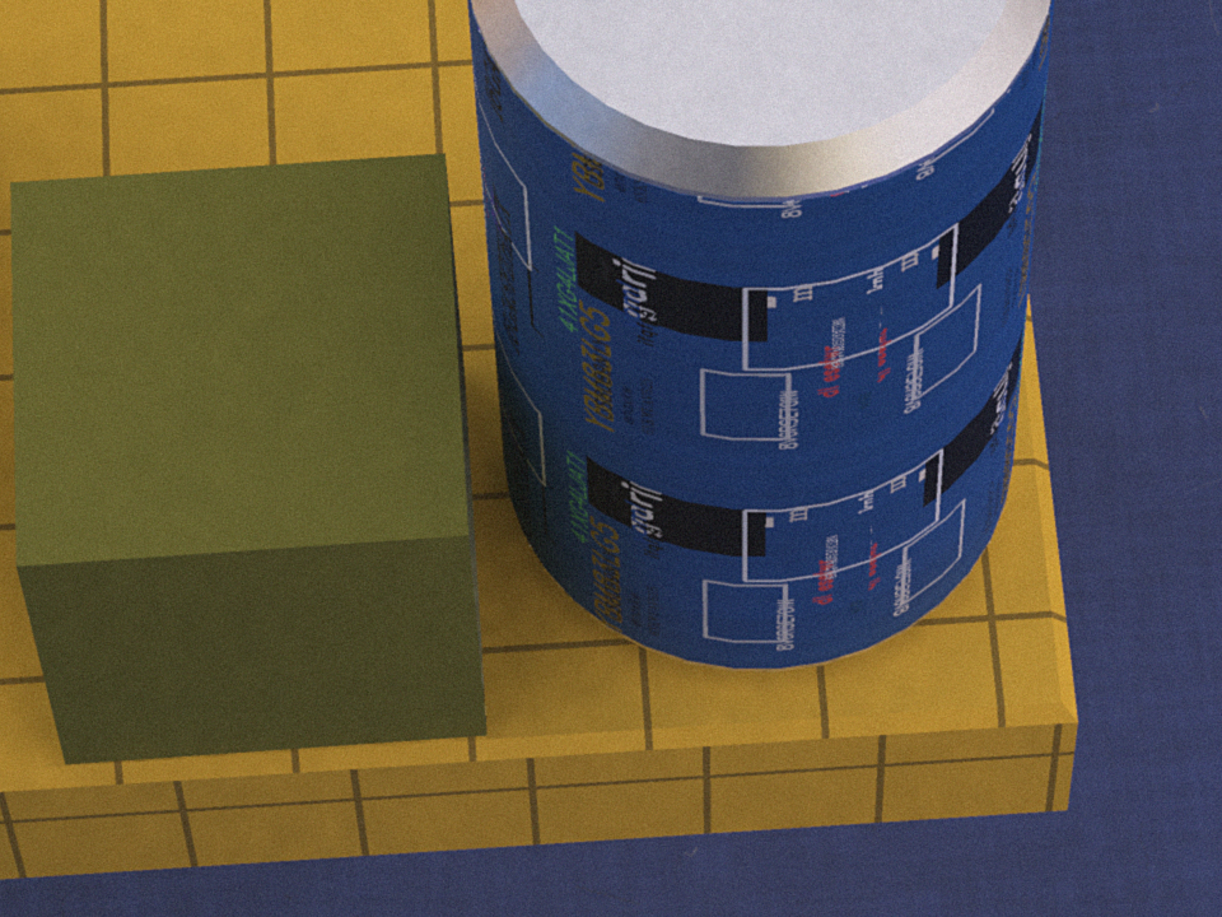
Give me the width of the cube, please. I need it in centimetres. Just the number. 5.4
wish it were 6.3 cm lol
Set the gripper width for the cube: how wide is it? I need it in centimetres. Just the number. 5.4
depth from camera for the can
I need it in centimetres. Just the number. 61.3
